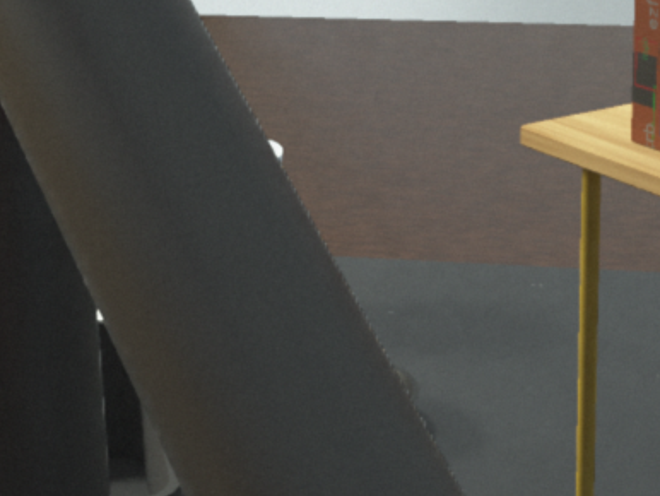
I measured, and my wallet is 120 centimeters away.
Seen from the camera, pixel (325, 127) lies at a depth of 443 centimeters.
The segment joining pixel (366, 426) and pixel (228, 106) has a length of 8 centimeters.
